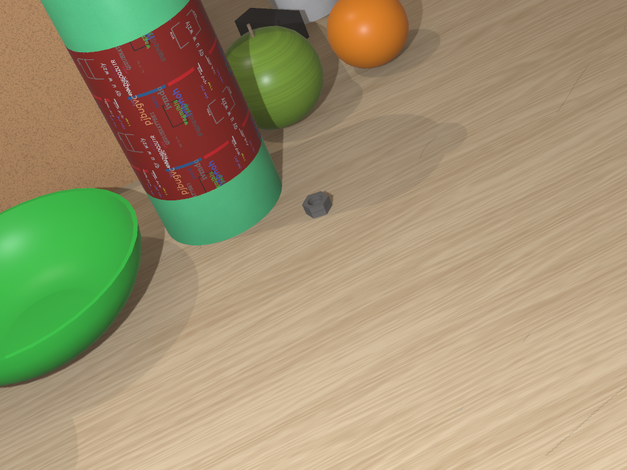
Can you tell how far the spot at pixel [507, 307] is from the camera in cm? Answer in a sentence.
It's about 56 cm away.
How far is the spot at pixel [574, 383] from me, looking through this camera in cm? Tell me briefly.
51 cm, roughly.
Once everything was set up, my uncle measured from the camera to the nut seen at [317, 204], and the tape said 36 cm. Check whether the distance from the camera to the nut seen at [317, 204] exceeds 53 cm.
No
